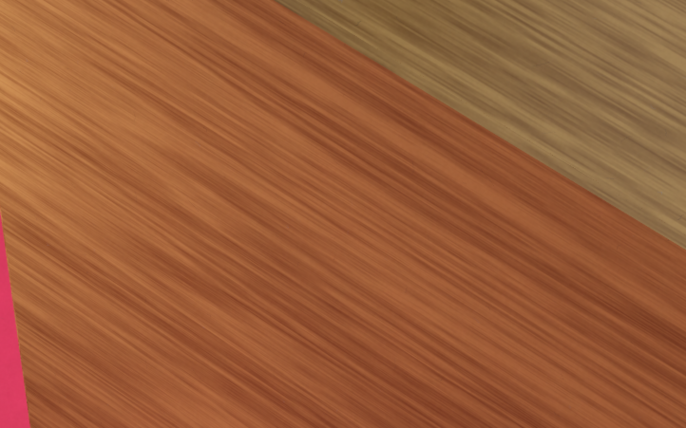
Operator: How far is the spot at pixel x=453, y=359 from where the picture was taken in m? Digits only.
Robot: 0.814
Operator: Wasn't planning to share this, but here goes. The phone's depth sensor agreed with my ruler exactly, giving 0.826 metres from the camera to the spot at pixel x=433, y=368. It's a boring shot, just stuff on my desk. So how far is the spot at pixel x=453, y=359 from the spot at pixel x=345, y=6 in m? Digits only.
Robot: 0.135
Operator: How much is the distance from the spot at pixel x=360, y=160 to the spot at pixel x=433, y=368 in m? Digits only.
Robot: 0.092
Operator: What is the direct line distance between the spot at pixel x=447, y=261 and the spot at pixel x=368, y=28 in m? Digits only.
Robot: 0.083
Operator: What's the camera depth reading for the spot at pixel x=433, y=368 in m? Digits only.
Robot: 0.826
